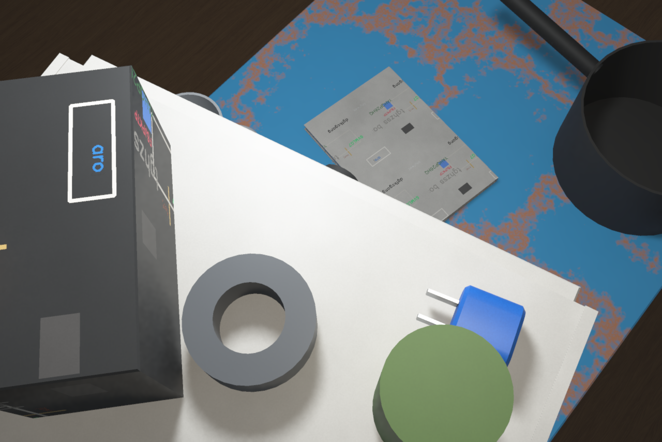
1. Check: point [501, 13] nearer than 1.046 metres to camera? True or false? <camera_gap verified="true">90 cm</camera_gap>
True.
